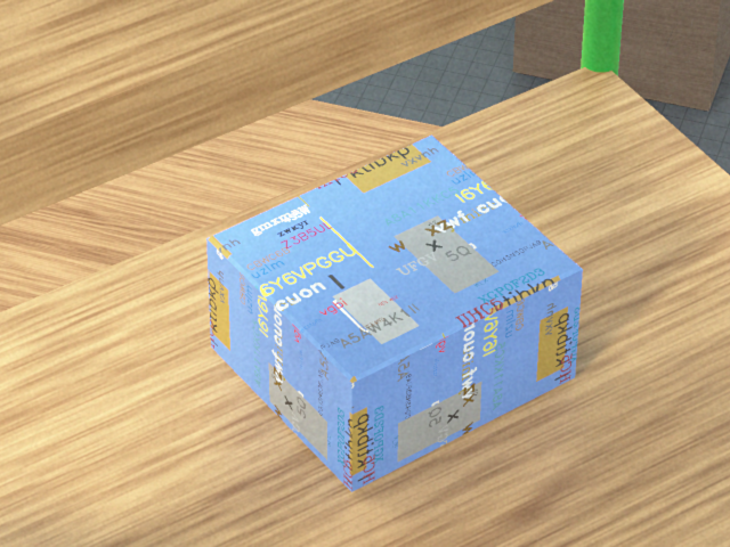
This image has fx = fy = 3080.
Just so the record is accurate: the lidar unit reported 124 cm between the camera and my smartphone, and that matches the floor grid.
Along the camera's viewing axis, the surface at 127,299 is 75 cm out.
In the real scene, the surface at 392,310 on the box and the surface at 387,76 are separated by 196 cm, point to point.
